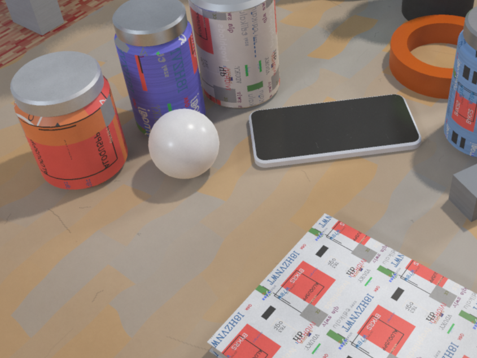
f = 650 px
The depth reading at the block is 476mm.
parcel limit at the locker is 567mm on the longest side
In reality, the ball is 55mm wide.
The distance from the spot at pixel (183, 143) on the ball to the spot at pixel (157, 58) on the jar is 71mm.
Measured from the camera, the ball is 498mm away.
